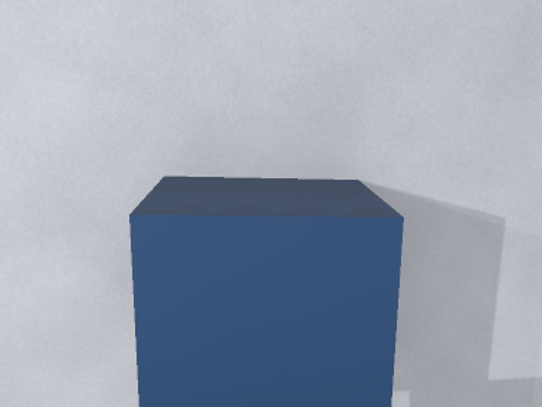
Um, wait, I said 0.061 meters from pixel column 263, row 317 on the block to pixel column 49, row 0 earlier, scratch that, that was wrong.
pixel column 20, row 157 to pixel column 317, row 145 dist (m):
0.066
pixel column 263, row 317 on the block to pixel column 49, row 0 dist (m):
0.083
